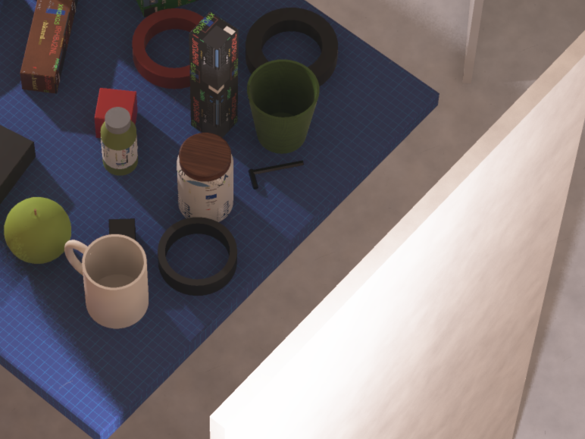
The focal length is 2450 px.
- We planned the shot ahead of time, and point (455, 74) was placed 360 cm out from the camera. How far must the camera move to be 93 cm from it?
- 267 cm.
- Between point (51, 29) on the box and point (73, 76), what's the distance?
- 6 cm.
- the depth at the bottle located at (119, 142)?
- 255 cm.
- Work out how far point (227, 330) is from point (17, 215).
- 90 cm.
